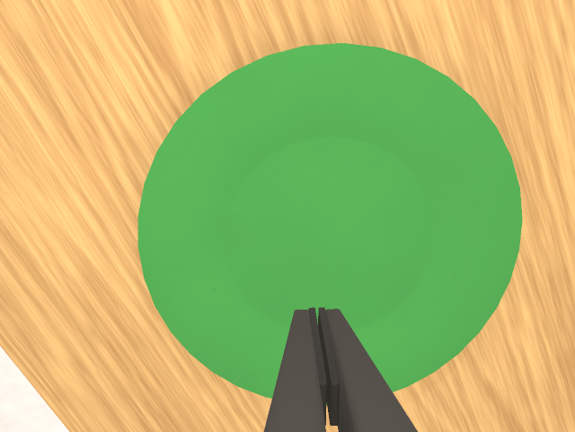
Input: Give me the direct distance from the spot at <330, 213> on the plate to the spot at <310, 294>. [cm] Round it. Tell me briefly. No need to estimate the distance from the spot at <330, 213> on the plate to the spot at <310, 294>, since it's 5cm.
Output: 5cm, as you mentioned.
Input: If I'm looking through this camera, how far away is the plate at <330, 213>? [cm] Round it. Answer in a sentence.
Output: It's 23cm away.
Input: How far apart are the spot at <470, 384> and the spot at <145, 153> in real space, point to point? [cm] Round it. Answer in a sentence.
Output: I get 24cm.
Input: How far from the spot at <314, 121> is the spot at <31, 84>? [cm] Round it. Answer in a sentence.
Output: I get 14cm.
